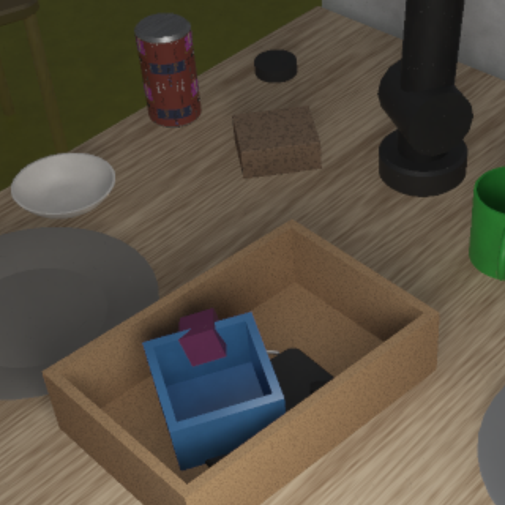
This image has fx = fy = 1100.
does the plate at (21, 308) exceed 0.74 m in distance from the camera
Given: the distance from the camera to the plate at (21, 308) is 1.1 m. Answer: yes
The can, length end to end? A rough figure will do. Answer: 0.13 m
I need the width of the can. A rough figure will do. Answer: 0.06 m
